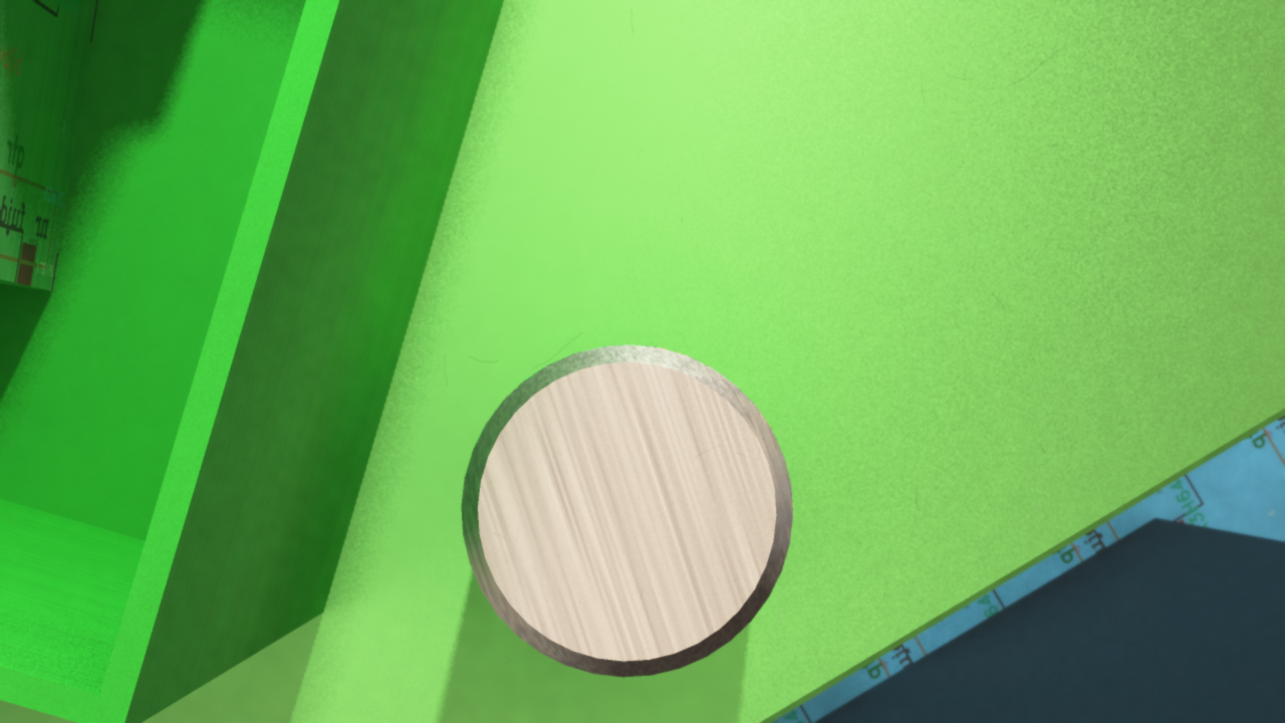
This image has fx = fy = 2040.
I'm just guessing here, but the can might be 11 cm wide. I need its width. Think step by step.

Depth ~ 45.3 cm
Edges: (479, 436), (774, 584)
Apparent size = sqrt((774 - 479)**2 + (584 - 436)**2) = 330 px
Physical size = depth * apparent size / focal length = 45.3 * 330 / 2040 = 7.3 cm
